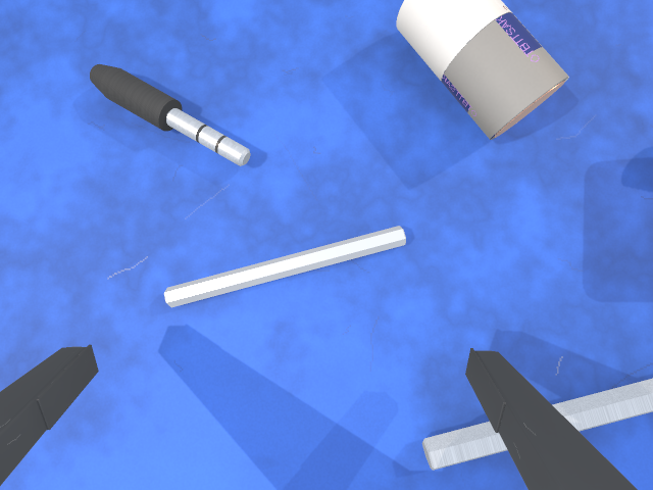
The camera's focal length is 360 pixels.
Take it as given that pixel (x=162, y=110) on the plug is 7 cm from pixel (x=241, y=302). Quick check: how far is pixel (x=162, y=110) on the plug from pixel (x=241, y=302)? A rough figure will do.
7 cm
